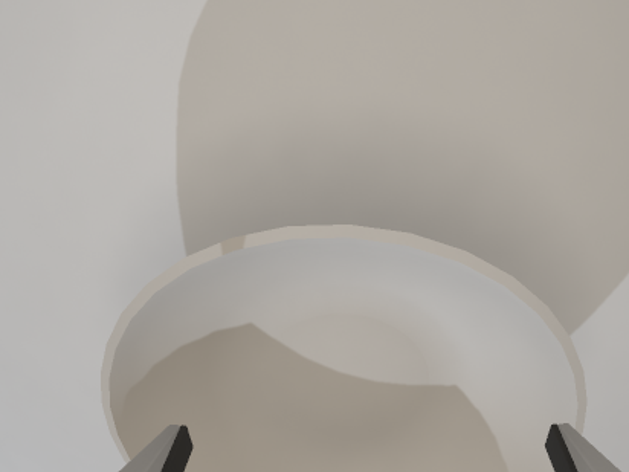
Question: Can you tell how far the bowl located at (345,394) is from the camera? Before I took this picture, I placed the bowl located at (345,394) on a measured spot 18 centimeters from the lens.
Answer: 18 centimeters

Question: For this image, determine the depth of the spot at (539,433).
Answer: 14.6 centimeters

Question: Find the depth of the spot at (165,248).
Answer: 16.7 centimeters

